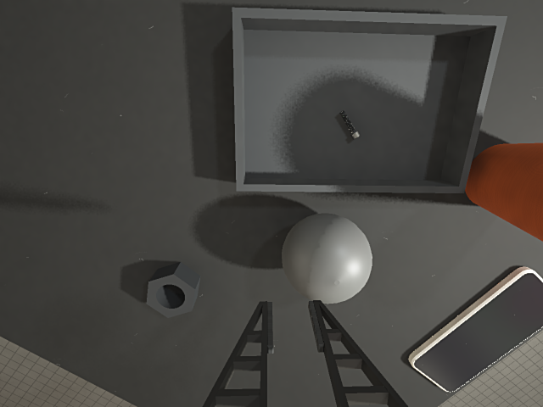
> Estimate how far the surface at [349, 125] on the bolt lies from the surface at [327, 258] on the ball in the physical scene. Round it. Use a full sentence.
The 3D distance between the surface at [327, 258] on the ball and the surface at [349, 125] on the bolt comes to 0.1 m.
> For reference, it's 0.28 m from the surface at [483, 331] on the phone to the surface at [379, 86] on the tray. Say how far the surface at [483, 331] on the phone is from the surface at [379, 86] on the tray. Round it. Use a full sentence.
The vector from the surface at [483, 331] on the phone to the surface at [379, 86] on the tray has a length of 0.28 m.
